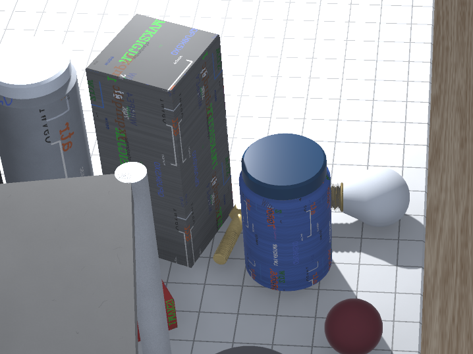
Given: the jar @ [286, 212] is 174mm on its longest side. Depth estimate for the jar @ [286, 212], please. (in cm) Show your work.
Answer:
Real size ≈ 17.4 cm (given)
Opposite edges: (283, 133), (287, 290)
Size in pixels = √((287 - 283)² + (290 - 133)²) = 157 px
Focal length ≈ 1430 px
Depth = focal length · real size / size in pixels = 1430 · 17.4 / 157 = 158.5 cm
